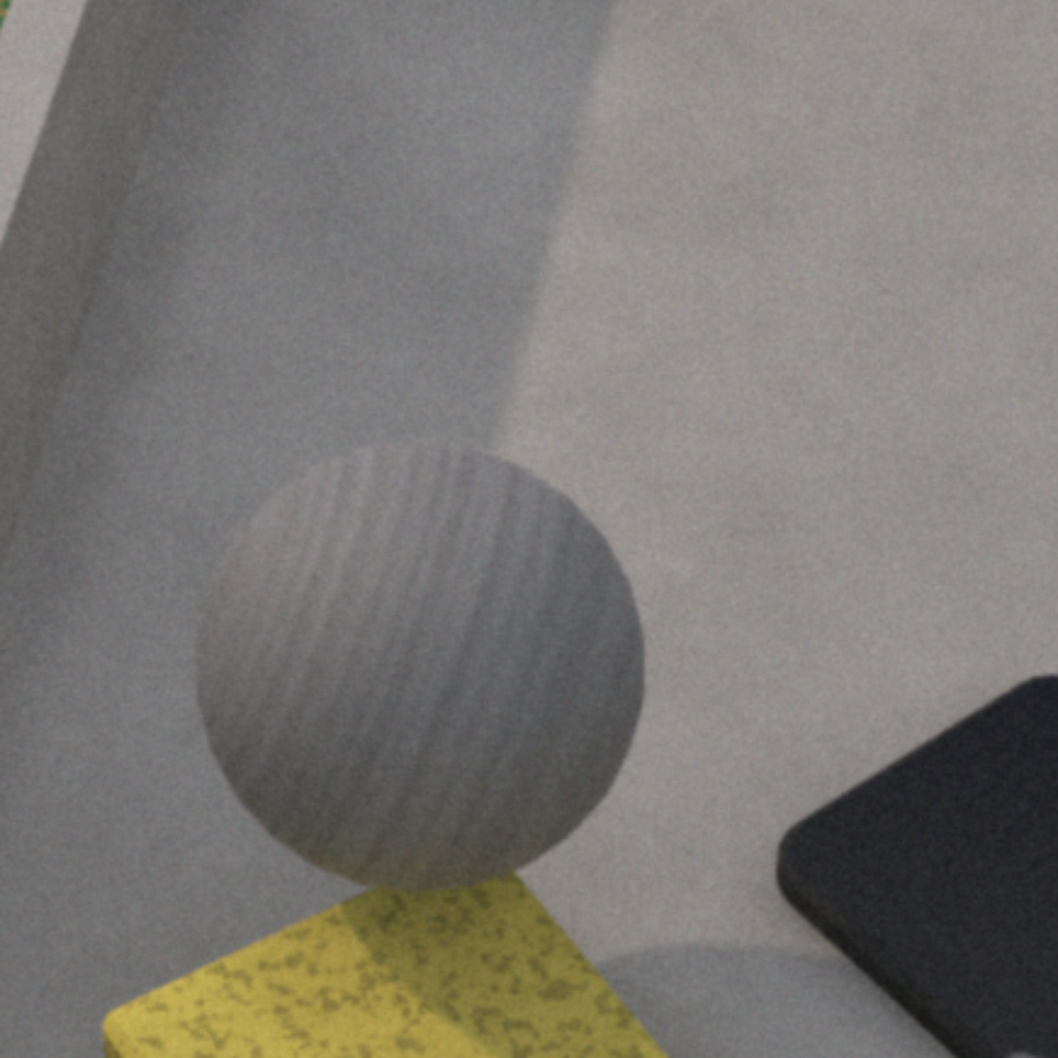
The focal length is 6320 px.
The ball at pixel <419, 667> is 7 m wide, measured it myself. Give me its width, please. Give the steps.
7 m can't be right, so I'll go by the picture.
Depth ≈ 100.6 cm
Edge pixels: (219, 566), (619, 767)
Apparent size = √((619 - 219)² + (767 - 566)²) = 448 px
Real size = depth · apparent size / focal length = 100.6 · 448 / 6320 = 7.1 cm
